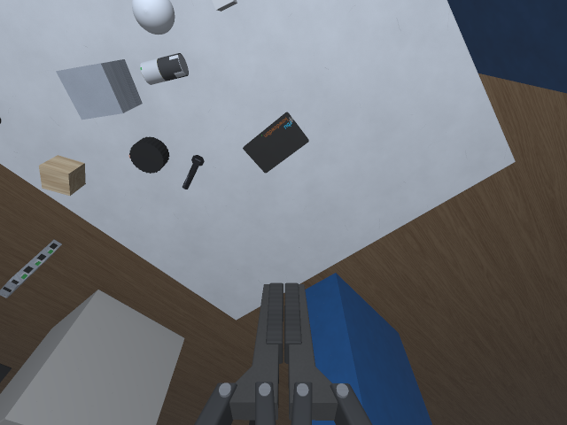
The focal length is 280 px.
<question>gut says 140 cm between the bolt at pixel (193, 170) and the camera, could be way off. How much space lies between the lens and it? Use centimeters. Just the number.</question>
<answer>42.3</answer>
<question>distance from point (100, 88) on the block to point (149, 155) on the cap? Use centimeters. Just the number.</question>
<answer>10</answer>
